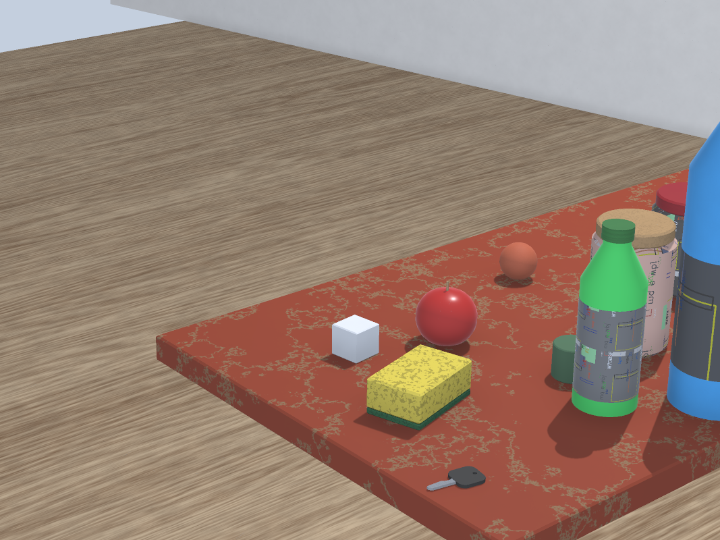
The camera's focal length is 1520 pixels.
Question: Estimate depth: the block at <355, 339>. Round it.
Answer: about 152 centimeters

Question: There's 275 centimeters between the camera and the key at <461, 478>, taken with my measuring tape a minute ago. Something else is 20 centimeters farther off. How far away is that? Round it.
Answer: 295 centimeters

